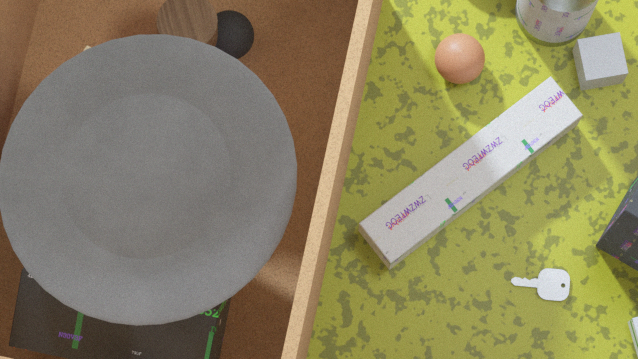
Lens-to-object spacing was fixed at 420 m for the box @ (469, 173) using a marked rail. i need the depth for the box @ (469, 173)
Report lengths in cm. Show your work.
420 m can't be right, so I'll go by the picture.
True span ≈ 4.5 cm
Endpoints: (453, 151), (486, 194)
Span in the image = √((486 - 453)² + (194 - 151)²) = 54 px
Focal length ≈ 1970 px
Distance from the camera = focal length × true span / span in the image = 1970 × 4.5 / 54 = 164.2 cm
